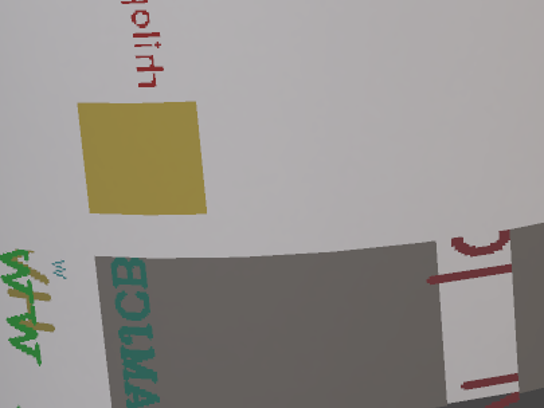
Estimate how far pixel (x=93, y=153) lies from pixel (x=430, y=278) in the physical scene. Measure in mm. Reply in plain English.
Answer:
It's about 24 mm.
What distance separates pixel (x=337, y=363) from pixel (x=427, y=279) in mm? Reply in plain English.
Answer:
They're about 8 mm apart.
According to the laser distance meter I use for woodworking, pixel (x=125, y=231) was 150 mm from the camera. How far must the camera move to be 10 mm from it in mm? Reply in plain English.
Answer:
That comes to 140 mm.
